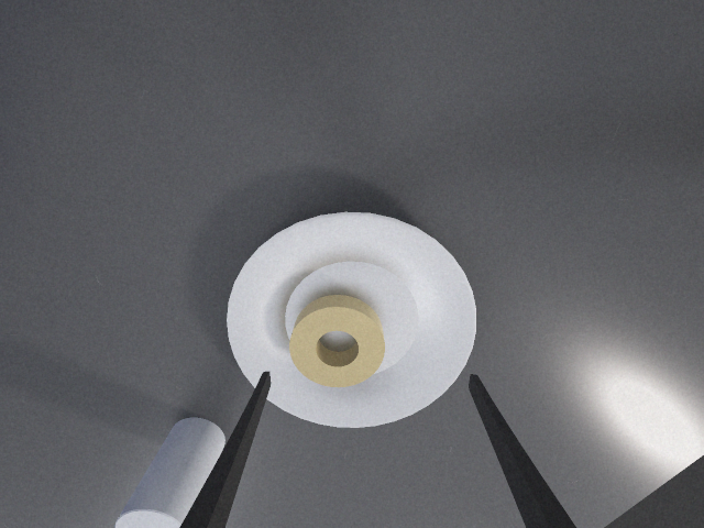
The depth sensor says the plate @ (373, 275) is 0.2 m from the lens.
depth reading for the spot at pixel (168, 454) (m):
0.215
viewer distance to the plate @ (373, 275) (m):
0.2
